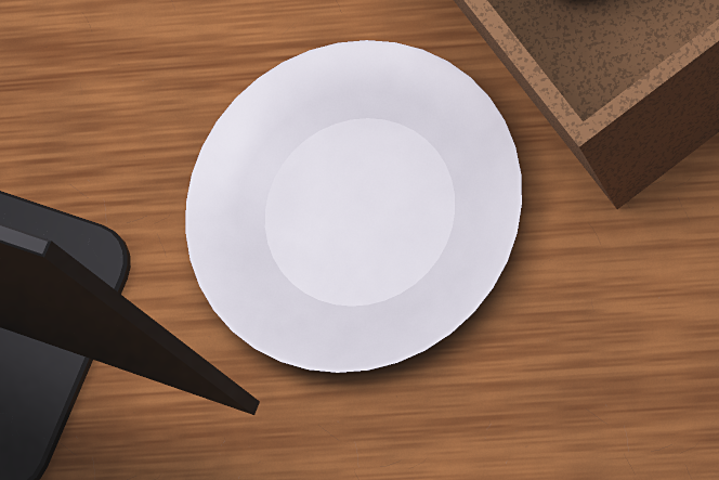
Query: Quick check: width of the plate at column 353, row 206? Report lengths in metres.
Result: About 0.2 m.
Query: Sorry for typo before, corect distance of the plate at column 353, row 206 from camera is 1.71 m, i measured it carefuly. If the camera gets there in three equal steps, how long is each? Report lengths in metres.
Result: 0.57 m.
